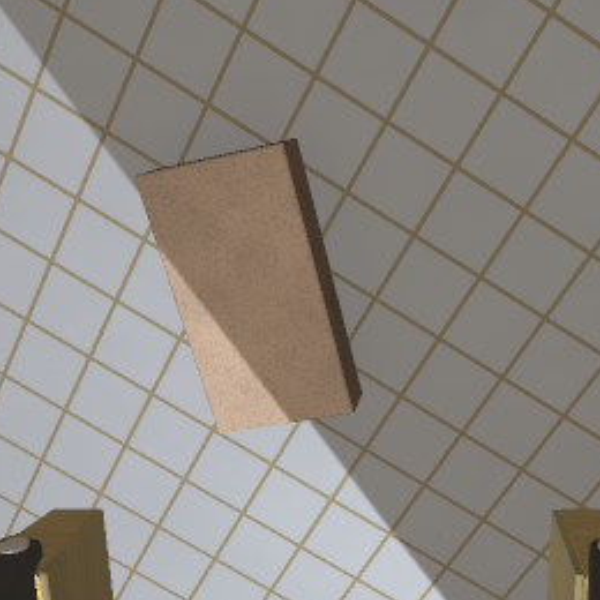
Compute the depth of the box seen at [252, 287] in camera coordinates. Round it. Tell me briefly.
In camera coordinates, the box seen at [252, 287] has a depth of 35 cm.
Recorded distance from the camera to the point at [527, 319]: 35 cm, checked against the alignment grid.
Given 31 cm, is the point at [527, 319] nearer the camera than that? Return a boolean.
False
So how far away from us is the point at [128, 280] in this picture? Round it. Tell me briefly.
Relative to the camera, the point at [128, 280] sits at a depth of 39 cm.
